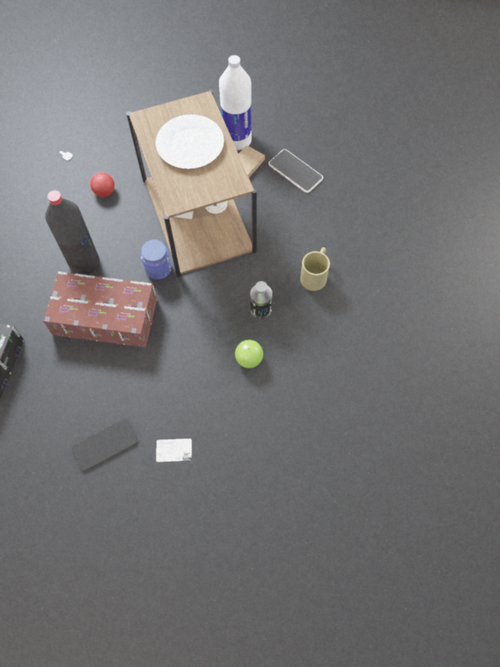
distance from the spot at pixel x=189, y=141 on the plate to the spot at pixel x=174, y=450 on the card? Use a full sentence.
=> The distance from the spot at pixel x=189, y=141 on the plate to the spot at pixel x=174, y=450 on the card is 0.78 m.
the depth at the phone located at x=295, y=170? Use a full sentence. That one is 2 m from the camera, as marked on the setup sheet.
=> The z-distance from the camera to the phone located at x=295, y=170 is 2 m.
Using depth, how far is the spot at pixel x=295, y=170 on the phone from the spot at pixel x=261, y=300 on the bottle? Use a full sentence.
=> Taking depth into account, the spot at pixel x=295, y=170 on the phone and the spot at pixel x=261, y=300 on the bottle are 0.5 m apart.
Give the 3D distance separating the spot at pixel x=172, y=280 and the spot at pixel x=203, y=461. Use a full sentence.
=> A straight line from the spot at pixel x=172, y=280 to the spot at pixel x=203, y=461 would be 0.52 m long.
